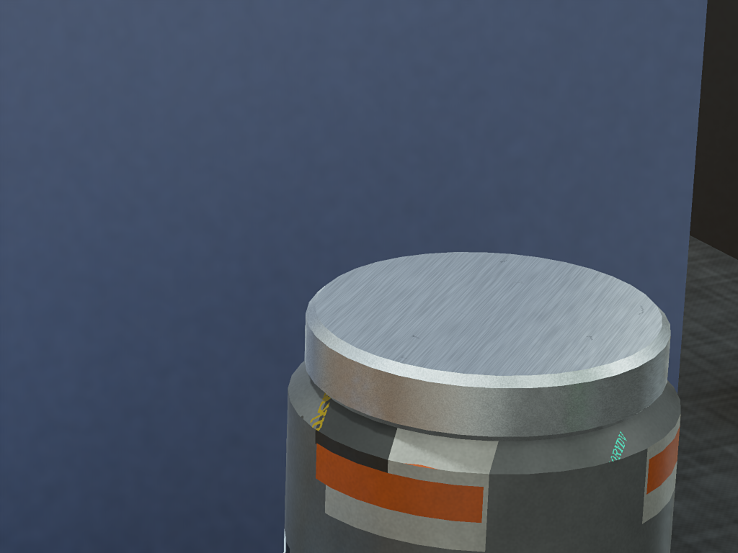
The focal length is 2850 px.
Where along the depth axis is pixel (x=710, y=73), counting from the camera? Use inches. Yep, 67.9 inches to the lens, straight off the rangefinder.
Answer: 67.9 inches
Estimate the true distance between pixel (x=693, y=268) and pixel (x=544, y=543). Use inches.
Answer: approx. 23 inches
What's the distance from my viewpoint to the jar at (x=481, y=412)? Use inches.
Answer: approx. 26.6 inches
